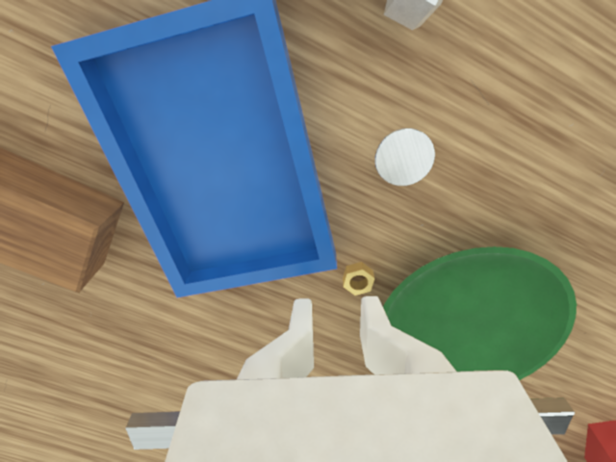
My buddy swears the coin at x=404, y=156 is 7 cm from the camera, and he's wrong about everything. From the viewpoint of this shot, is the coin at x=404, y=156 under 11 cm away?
No
